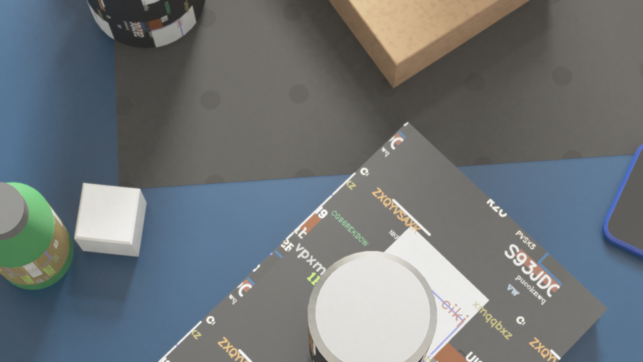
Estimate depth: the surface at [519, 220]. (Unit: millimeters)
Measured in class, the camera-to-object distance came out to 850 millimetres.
850 millimetres
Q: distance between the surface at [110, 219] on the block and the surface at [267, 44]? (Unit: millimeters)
Approximately 156 millimetres
